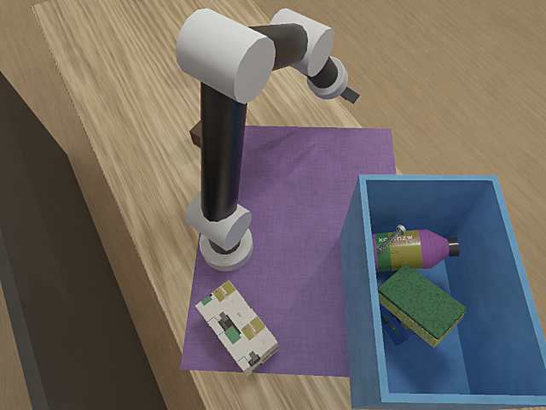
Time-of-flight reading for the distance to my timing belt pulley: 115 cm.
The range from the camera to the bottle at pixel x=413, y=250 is 61 cm.
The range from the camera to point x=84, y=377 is 73 cm.
